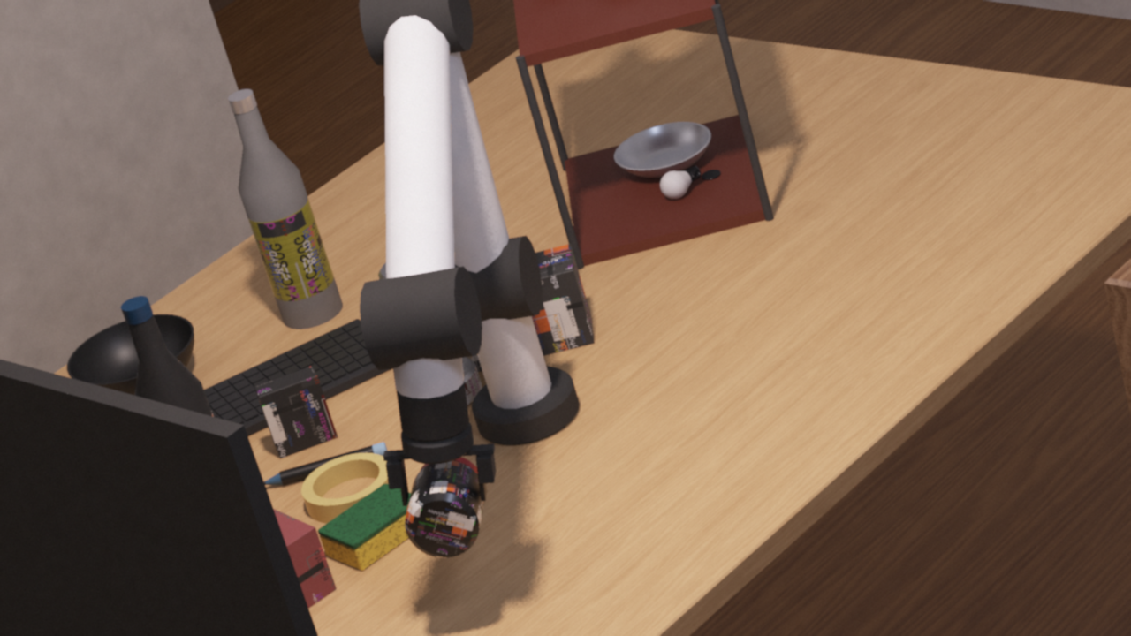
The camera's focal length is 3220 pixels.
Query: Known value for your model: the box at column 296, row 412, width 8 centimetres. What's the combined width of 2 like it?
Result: 16 centimetres
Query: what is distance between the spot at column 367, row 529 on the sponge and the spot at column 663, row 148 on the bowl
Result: 98 centimetres
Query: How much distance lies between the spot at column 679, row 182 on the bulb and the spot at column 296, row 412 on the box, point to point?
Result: 68 centimetres
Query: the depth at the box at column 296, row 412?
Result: 418 centimetres
